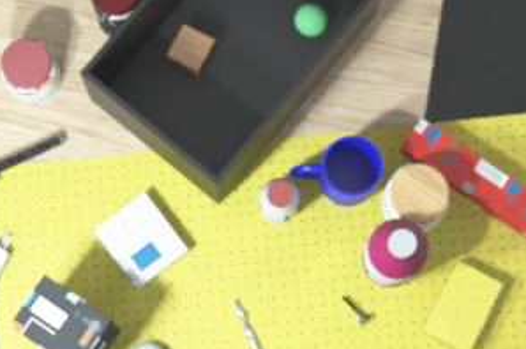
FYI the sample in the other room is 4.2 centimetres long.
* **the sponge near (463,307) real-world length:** 9 centimetres
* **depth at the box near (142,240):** 219 centimetres
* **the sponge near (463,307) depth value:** 218 centimetres
